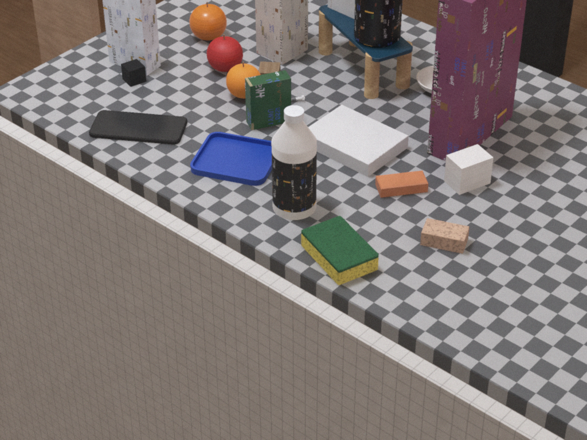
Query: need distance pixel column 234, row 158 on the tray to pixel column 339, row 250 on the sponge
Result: That's roughly 0.32 meters.
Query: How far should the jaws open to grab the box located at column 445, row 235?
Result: Approximately 0.04 meters.
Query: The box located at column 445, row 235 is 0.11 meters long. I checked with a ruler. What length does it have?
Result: It's 0.11 meters, as stated.
